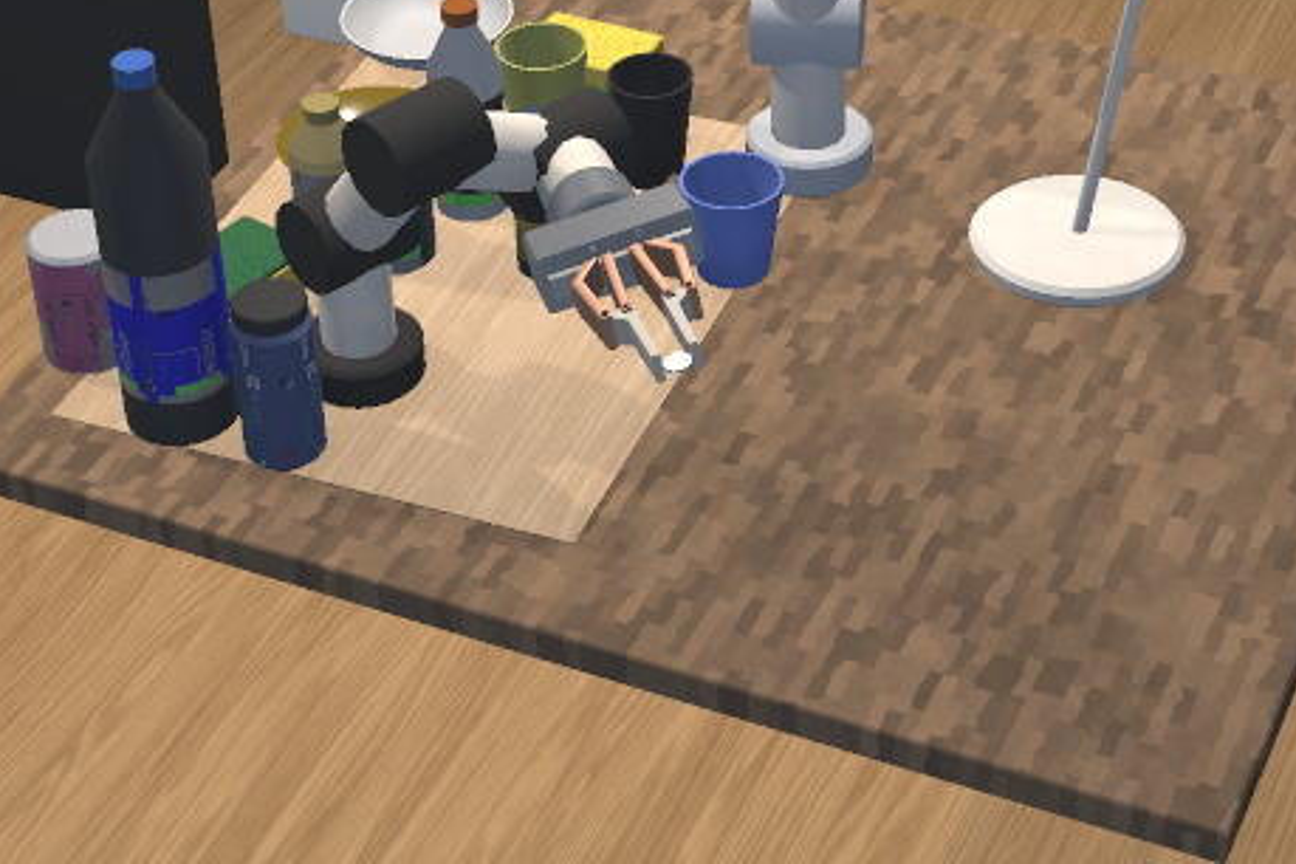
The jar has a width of 0.2 feet.
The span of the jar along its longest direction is 0.5 feet.
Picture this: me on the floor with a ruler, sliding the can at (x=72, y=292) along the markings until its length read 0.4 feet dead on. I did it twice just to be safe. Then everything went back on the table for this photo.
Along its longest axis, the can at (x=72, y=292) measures 0.4 feet.
